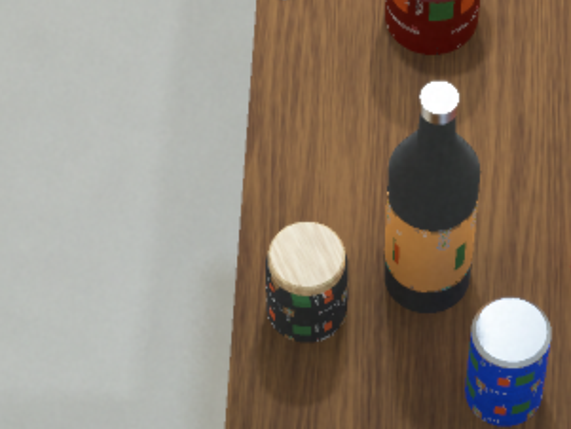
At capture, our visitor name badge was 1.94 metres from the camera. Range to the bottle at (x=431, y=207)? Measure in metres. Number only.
2.36

